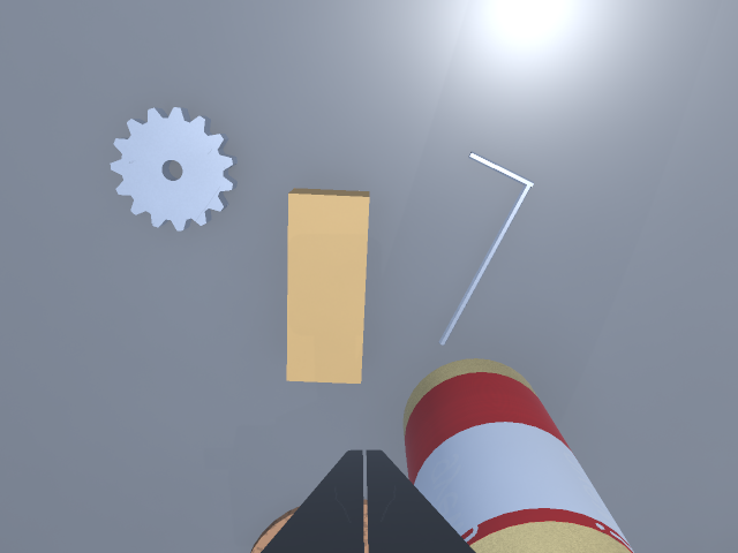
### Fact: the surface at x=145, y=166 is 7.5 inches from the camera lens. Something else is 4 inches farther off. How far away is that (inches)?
11.5

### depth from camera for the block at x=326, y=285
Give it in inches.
7.6

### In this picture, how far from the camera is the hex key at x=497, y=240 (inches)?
8

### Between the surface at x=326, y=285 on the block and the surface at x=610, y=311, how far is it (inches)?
4.2

